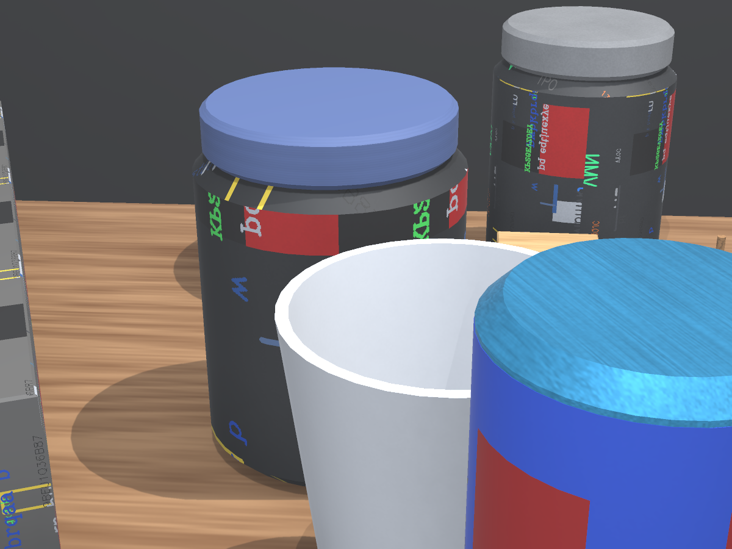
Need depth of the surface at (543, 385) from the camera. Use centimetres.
Roughly 14.9 centimetres
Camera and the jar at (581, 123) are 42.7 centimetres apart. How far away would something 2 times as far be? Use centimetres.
85.4 centimetres
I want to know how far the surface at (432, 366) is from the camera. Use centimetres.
Roughly 29.4 centimetres
